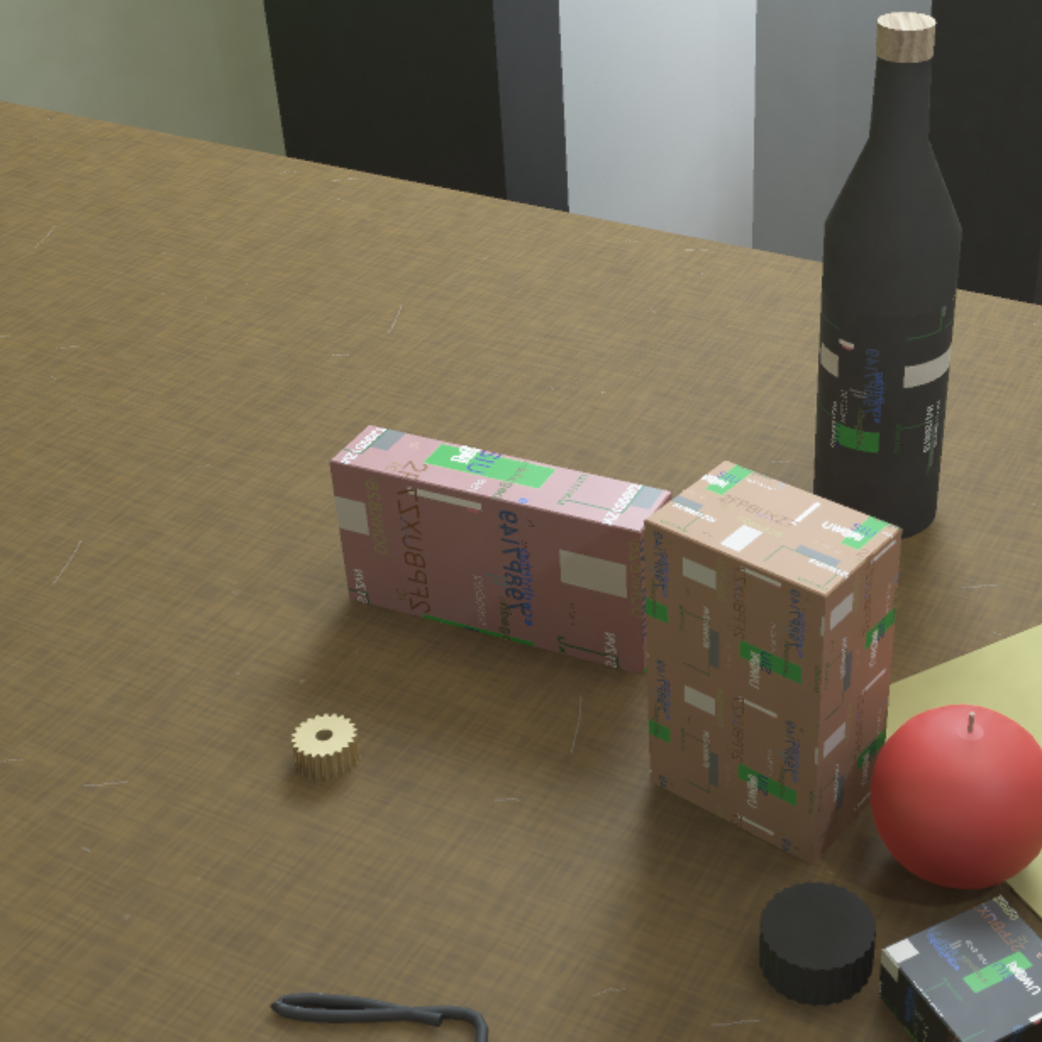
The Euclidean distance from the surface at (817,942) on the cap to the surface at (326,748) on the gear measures 267 mm.
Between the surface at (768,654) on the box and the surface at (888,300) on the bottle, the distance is 262 mm.
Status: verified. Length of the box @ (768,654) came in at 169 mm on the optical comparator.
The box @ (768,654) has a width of 112 mm.
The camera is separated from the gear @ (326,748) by 817 mm.
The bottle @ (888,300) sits 904 mm from the camera.
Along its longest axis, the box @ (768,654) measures 169 mm.
